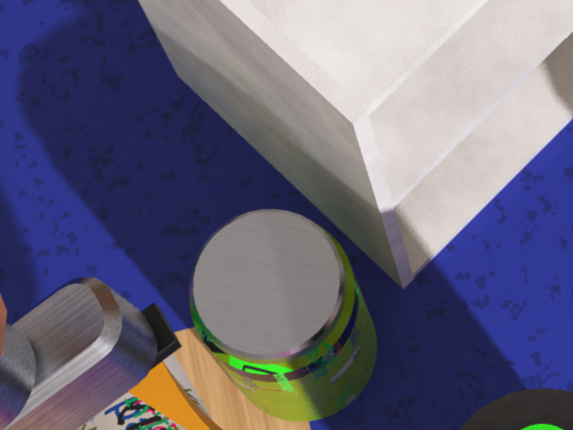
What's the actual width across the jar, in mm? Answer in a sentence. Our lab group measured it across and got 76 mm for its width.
It's 76 mm, as stated.
